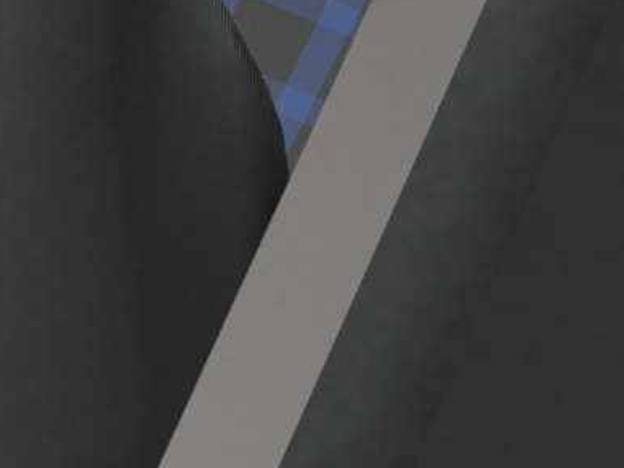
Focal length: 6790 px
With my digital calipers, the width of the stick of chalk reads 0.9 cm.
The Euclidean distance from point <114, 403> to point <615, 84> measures 19.8 cm.
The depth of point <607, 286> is 81.4 cm.
